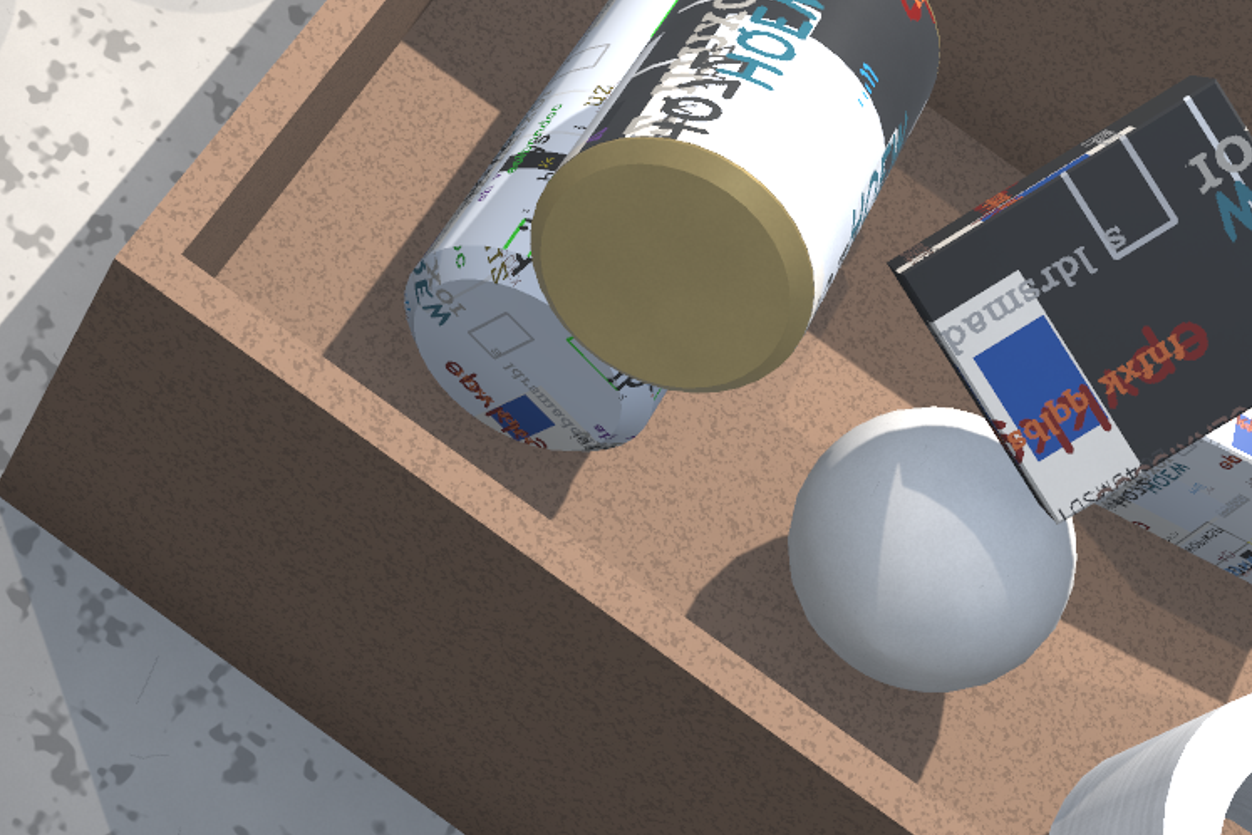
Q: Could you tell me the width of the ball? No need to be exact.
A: 3 inches
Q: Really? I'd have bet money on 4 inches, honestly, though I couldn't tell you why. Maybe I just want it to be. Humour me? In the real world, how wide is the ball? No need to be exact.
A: 3 inches
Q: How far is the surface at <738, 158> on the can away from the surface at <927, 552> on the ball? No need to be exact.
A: 6 inches
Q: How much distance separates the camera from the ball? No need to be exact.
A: 27 inches
